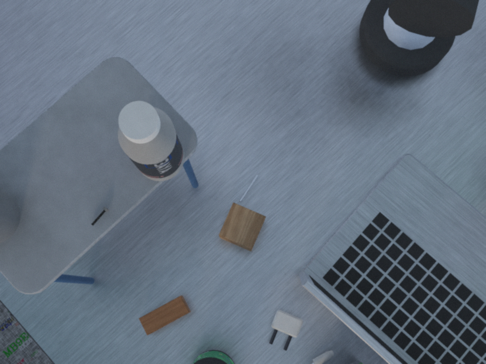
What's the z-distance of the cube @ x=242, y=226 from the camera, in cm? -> 75.1 cm
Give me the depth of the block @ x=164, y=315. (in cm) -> 74.8 cm
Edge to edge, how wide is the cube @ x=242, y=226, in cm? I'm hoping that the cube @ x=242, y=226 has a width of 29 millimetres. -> 4.3 cm
